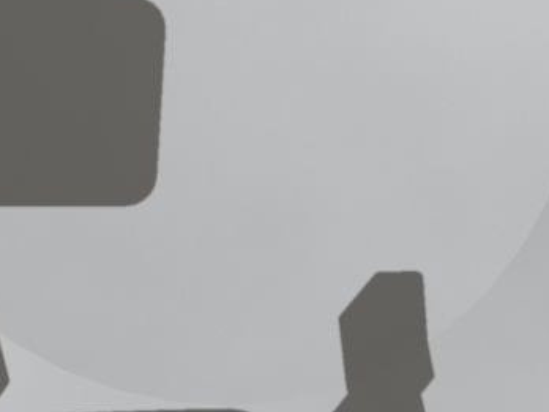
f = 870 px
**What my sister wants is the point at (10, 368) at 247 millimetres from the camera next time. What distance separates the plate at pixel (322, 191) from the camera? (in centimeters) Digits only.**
16.6

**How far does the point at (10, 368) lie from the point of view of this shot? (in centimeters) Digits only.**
18.2

